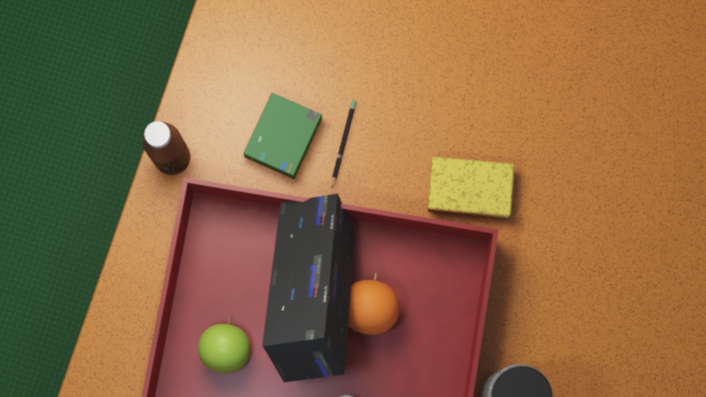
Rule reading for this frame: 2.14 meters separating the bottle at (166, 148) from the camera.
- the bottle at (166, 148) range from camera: 2.14 meters
